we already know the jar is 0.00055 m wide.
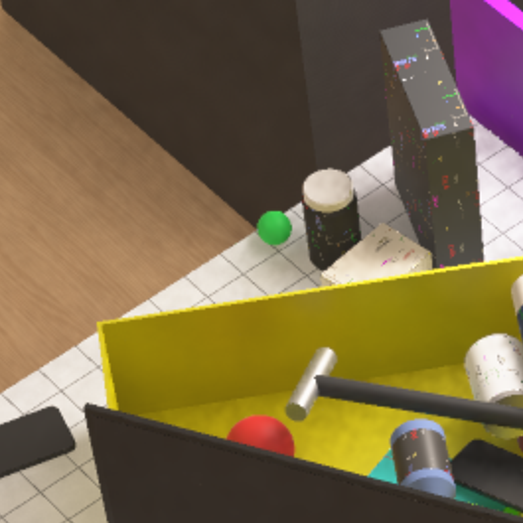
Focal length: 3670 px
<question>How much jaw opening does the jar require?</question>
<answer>It looks closer to 0.06 m, so I'd double-check that 0.00055 m.</answer>
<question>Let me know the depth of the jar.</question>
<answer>Depth: 4.45 m.</answer>
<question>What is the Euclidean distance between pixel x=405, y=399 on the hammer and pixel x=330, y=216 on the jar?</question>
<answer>About 0.33 m apart.</answer>
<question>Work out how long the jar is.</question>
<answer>It measures roughly 0.11 m.</answer>
